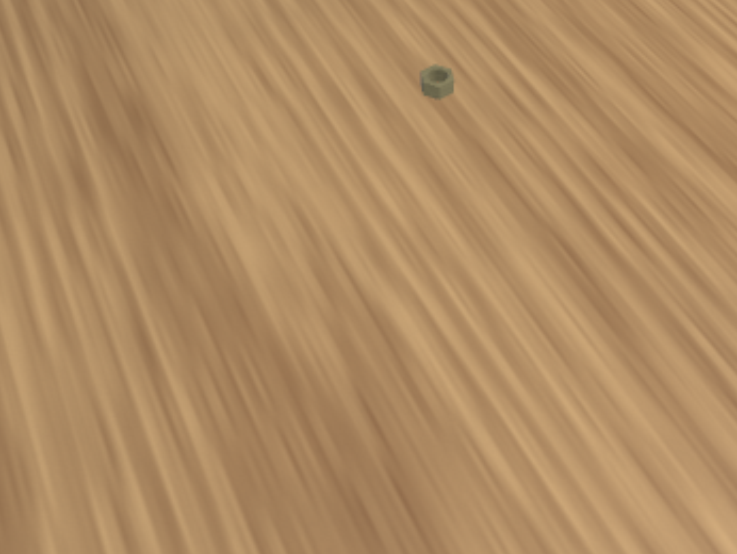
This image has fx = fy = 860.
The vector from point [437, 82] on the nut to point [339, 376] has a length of 11 cm.
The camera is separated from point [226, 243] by 23 cm.
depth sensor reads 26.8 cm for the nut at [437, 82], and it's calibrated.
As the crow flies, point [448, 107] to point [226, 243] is 8.1 cm.
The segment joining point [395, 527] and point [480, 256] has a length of 7.6 cm.
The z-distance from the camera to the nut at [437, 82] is 26.8 cm.
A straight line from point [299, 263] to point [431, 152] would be 5.4 cm long.
